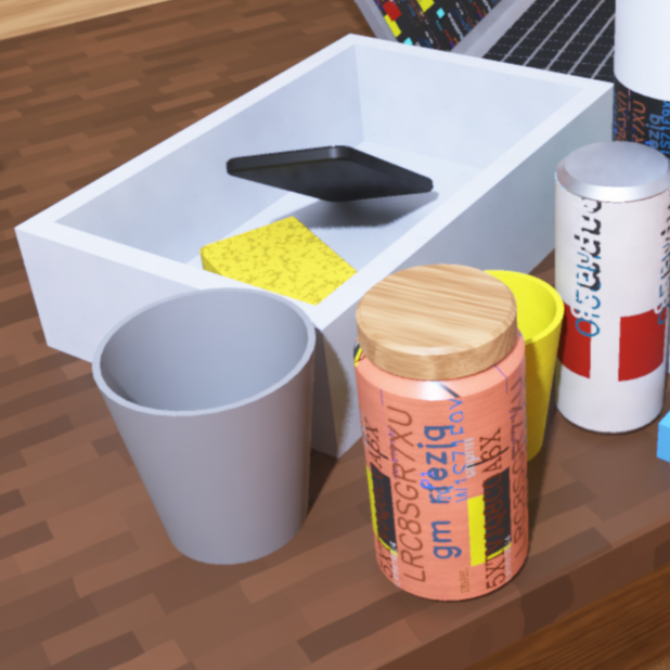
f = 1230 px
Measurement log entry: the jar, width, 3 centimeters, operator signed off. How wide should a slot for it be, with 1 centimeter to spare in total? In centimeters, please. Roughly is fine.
4 centimeters.
